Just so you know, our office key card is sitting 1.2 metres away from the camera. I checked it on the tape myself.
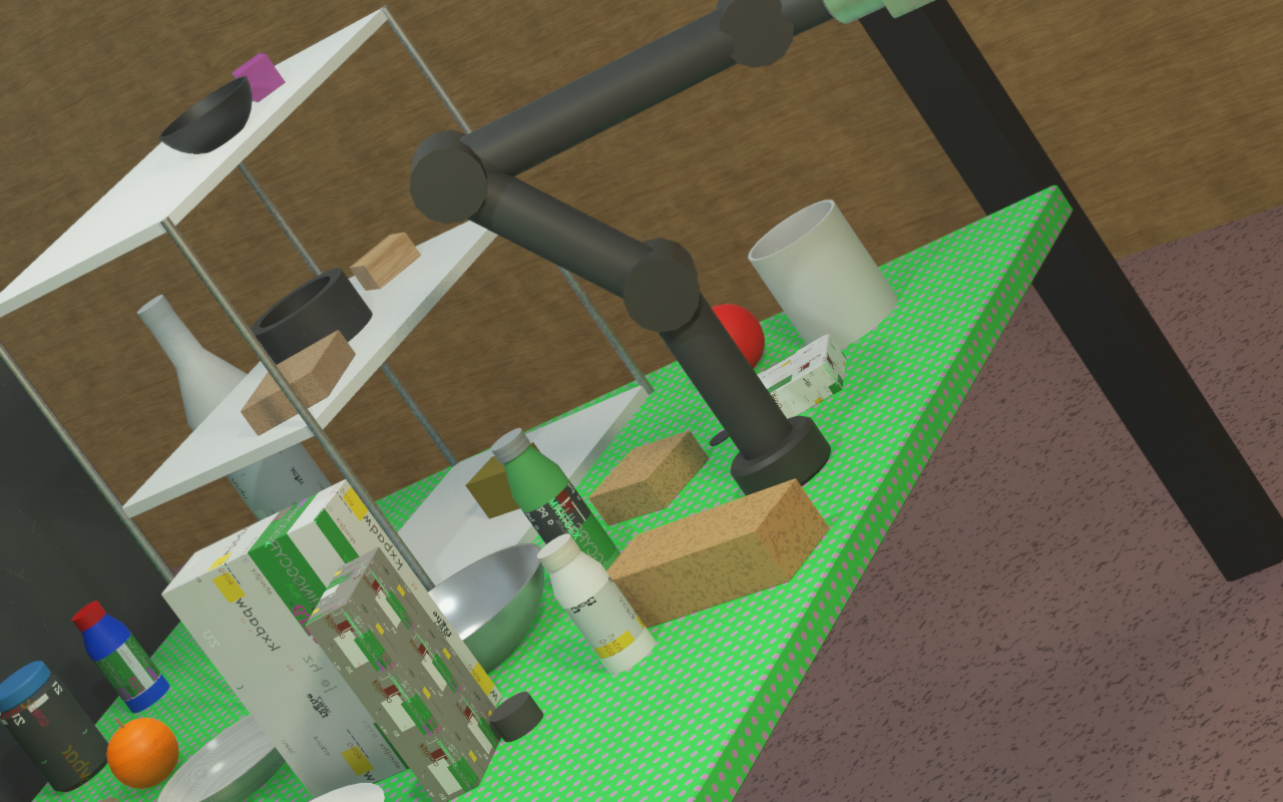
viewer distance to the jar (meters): 3.53
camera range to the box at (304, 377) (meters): 3.24
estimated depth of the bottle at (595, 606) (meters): 2.9
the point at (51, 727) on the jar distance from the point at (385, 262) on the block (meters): 0.52
